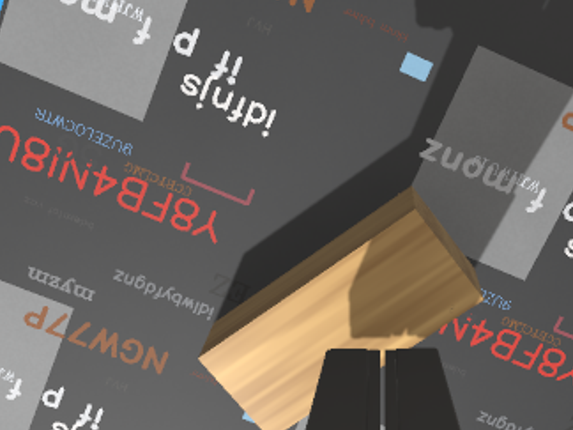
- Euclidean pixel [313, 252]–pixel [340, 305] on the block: 1.8 cm.
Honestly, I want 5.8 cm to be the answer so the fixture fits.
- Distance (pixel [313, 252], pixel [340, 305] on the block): 1.8 cm.
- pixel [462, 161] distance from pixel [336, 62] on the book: 3.4 cm.
